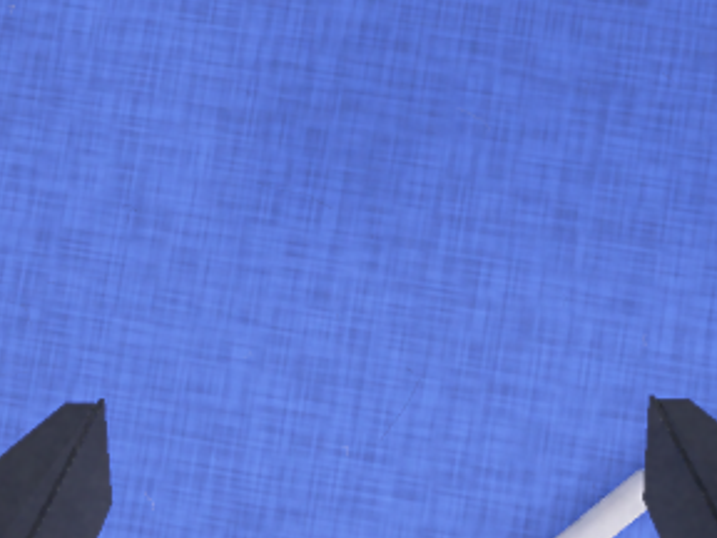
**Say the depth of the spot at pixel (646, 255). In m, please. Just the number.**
0.224

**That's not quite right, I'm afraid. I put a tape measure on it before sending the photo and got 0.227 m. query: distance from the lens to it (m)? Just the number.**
0.227

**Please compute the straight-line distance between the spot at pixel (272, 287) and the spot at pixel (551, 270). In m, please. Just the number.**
0.058

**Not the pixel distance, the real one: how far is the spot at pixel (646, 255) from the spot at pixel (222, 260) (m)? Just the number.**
0.088

